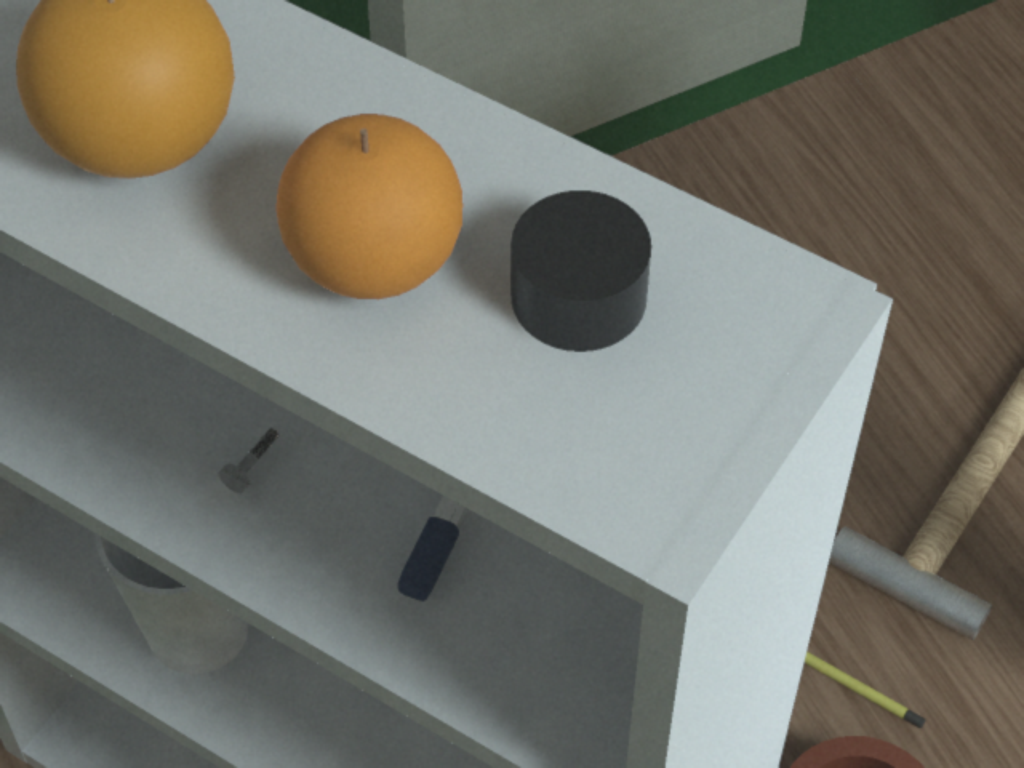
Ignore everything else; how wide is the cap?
~0.049 meters.
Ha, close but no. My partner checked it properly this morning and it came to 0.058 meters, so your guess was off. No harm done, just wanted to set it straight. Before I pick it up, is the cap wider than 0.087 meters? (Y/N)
N.
